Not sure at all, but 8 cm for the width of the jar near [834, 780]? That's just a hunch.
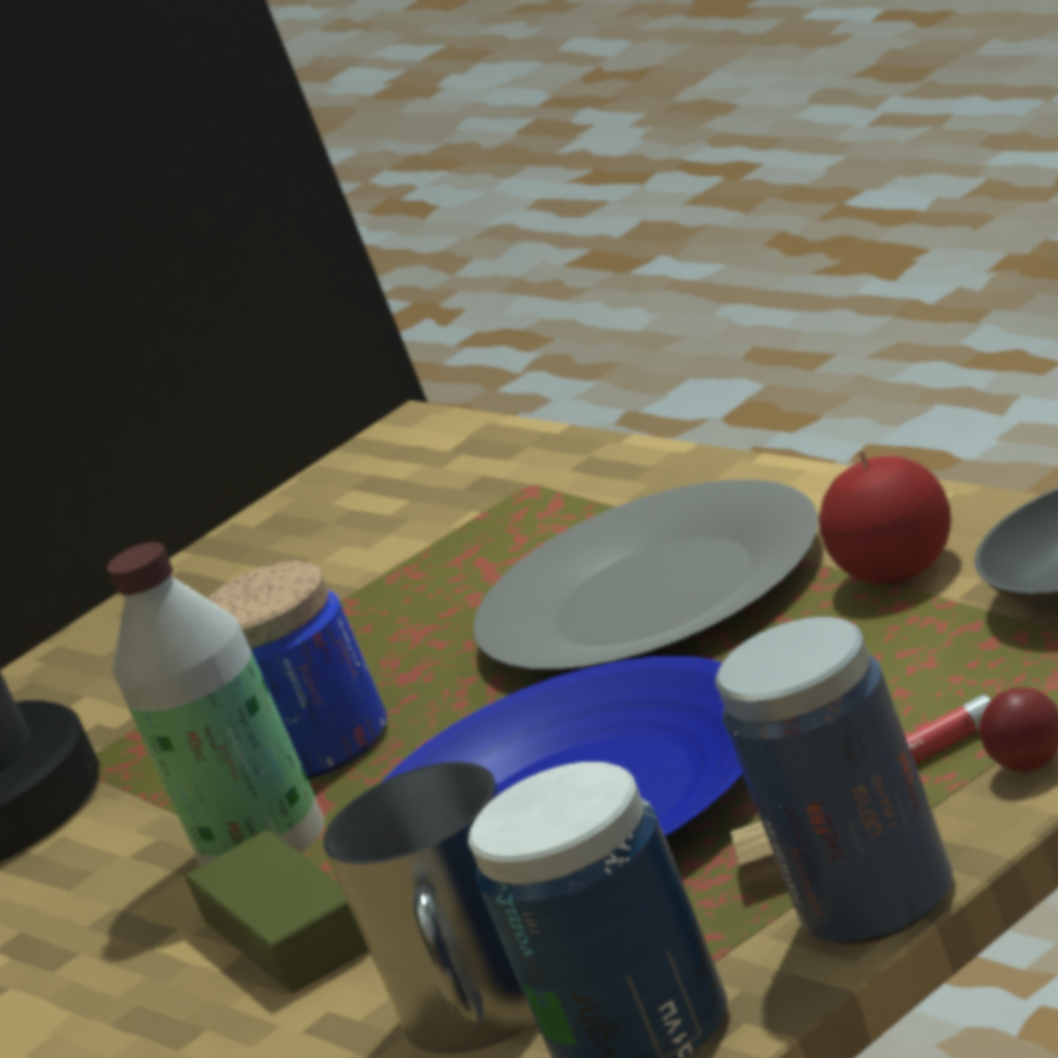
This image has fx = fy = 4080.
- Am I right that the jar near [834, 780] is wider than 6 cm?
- yes
